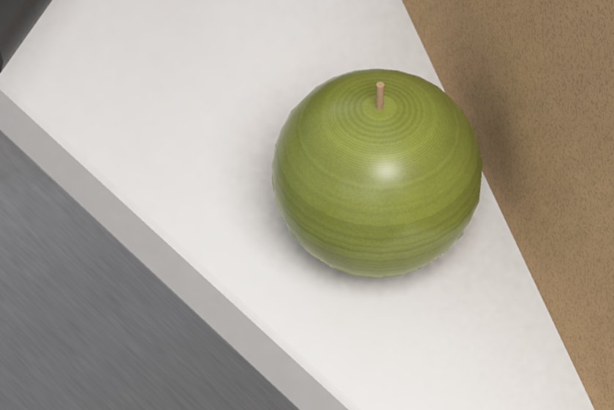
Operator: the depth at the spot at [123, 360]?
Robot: Approximately 1550 mm.
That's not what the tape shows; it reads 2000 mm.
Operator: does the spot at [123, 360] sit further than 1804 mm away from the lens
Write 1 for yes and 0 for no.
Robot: 1
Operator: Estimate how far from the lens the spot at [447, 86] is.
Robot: Approximately 918 mm.
